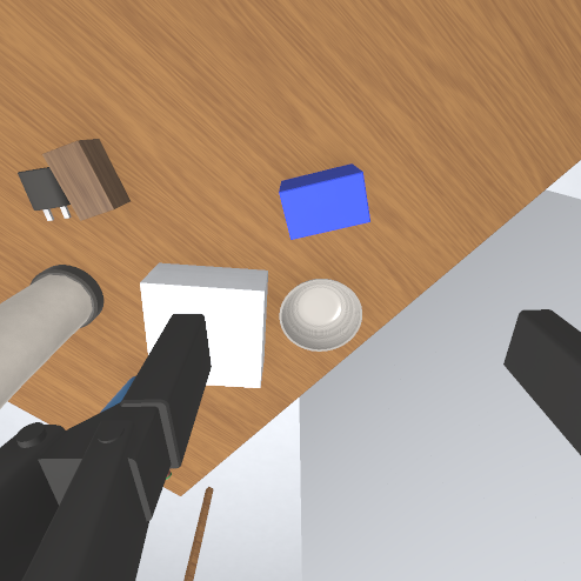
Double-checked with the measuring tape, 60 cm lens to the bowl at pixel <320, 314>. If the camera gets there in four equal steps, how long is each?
15 cm
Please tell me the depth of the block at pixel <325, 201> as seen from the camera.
43 cm
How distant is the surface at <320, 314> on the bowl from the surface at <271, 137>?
29 cm
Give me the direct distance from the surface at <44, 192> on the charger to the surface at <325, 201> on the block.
39 cm
